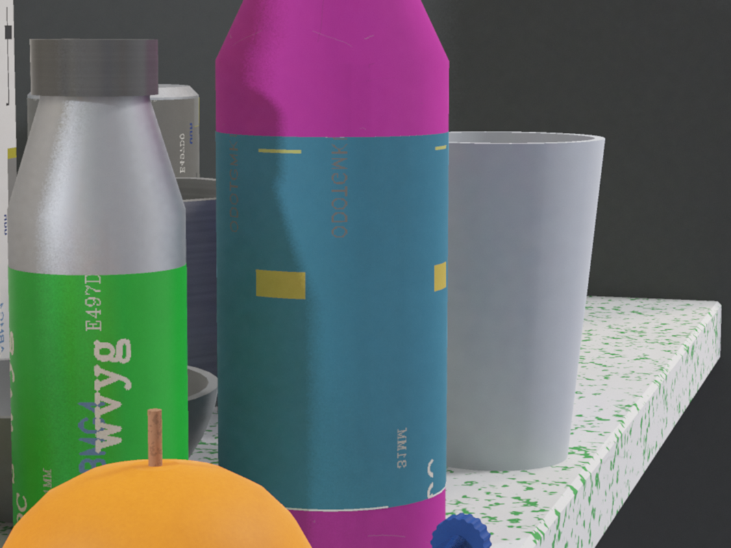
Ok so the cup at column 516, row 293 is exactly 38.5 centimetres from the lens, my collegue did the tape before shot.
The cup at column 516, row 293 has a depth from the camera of 38.5 centimetres.
